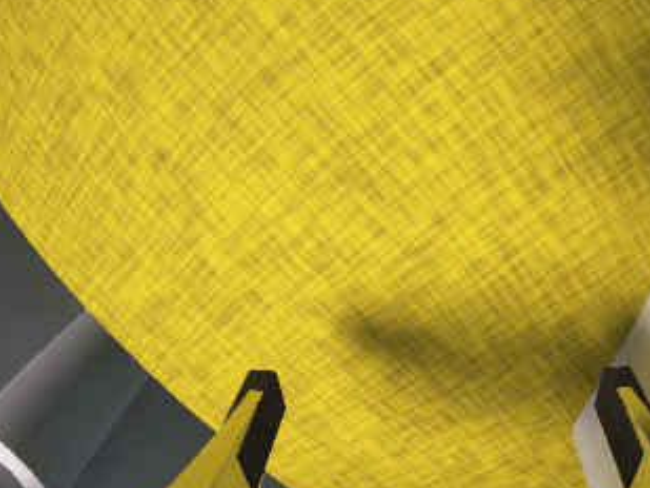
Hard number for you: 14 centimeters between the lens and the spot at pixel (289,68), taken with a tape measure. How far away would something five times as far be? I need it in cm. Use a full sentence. It works out to 70 centimeters.
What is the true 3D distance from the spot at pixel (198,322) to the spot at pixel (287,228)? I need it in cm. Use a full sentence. The segment joining the spot at pixel (198,322) and the spot at pixel (287,228) has a length of 5.8 centimeters.
